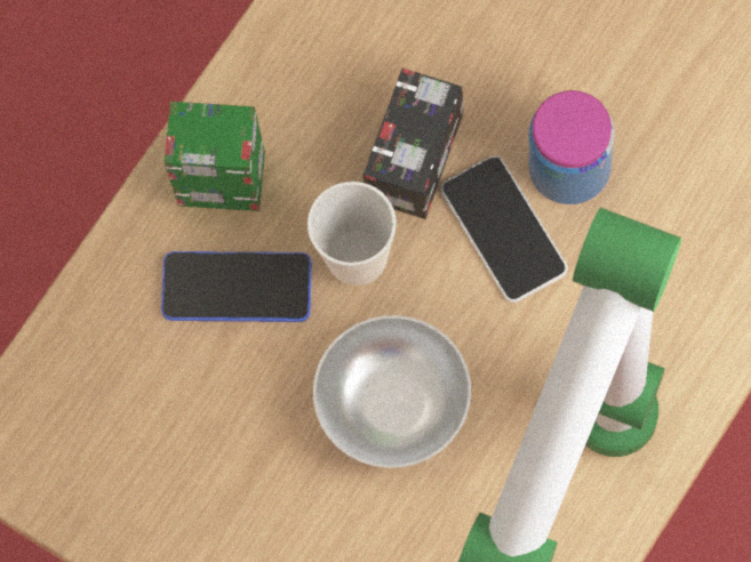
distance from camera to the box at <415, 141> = 3.05 m
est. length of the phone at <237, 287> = 0.15 m
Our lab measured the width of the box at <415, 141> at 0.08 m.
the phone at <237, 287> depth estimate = 3.32 m
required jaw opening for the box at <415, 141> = 0.08 m
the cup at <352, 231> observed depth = 3.34 m
